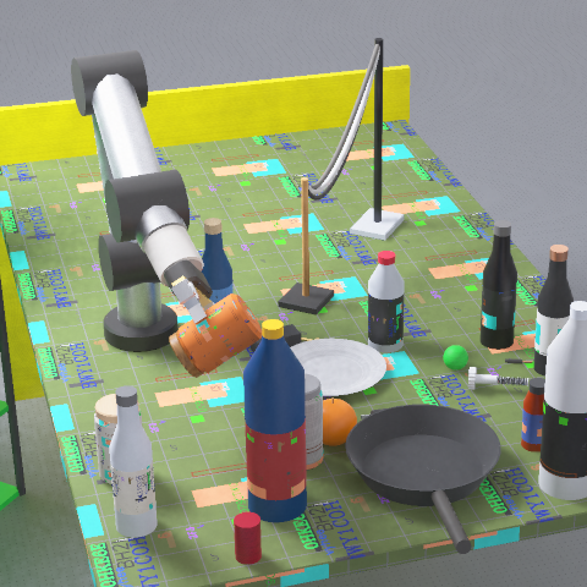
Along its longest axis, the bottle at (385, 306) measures 18 centimeters.
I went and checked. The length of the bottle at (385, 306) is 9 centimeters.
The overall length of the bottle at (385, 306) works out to 9 centimeters.
